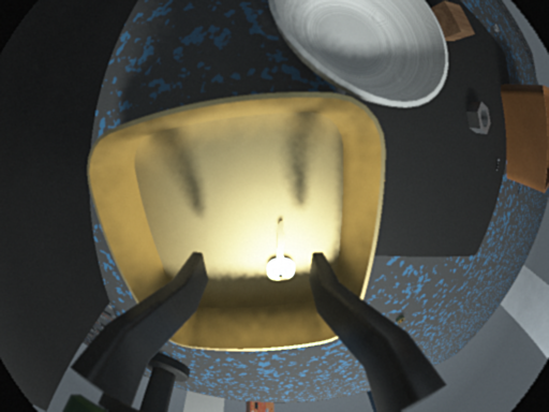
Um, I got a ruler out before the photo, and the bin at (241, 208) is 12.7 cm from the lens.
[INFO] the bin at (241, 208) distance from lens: 12.7 cm
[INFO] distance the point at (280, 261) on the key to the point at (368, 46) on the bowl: 16.9 cm
